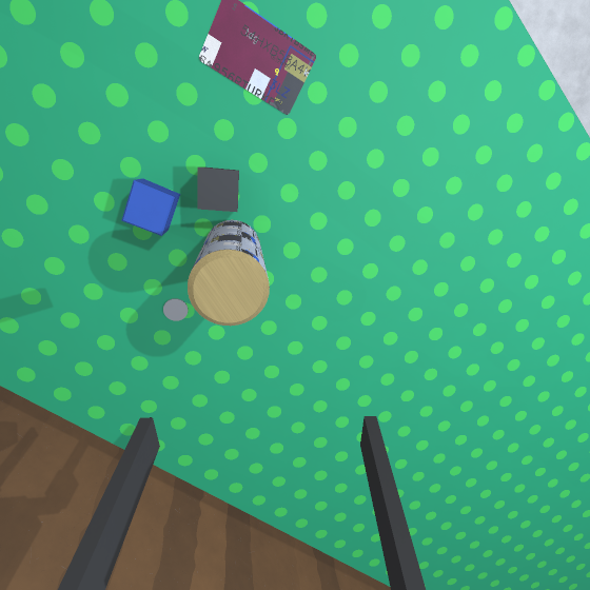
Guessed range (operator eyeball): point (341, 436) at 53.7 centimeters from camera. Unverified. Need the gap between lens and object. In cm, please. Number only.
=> 45.8
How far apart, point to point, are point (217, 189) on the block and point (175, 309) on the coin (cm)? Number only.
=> 13.6
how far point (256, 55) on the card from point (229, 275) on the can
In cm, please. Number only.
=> 20.4
